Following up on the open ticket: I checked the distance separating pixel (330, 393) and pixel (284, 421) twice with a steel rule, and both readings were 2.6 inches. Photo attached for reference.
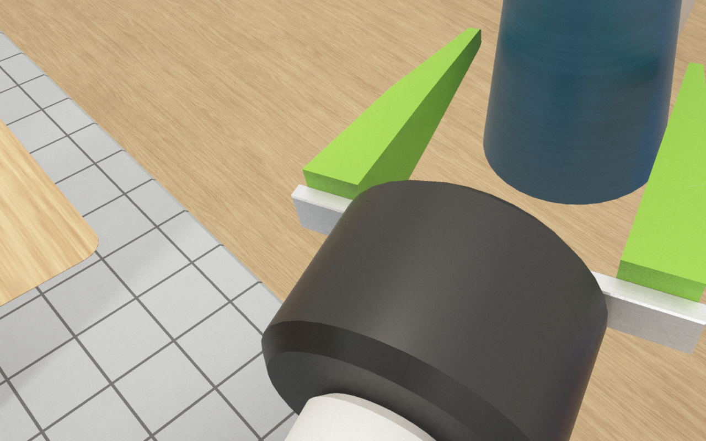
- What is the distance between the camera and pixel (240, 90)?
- The distance between the lens and pixel (240, 90) is 41.2 inches.
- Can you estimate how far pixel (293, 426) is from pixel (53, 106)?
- Going straight from pixel (53, 106) to pixel (293, 426) covers 7.7 inches.
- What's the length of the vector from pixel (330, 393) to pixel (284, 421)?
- Straight-line distance, pixel (330, 393) to pixel (284, 421): 2.6 inches.
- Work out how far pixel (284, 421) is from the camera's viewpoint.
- The depth at pixel (284, 421) is 6.9 inches.
